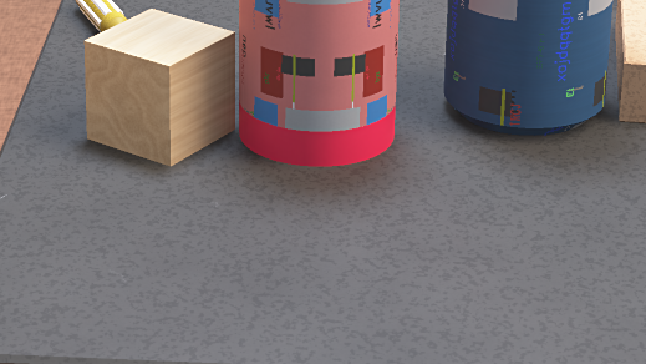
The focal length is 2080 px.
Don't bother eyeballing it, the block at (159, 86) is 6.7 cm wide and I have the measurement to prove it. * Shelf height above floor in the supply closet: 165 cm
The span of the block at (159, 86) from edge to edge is 6.7 cm.
